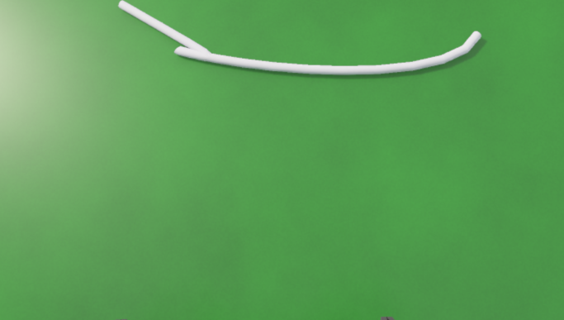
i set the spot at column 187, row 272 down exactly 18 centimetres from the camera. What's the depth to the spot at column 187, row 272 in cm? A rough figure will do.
18 centimetres
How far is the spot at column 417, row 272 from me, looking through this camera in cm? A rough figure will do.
about 18 centimetres
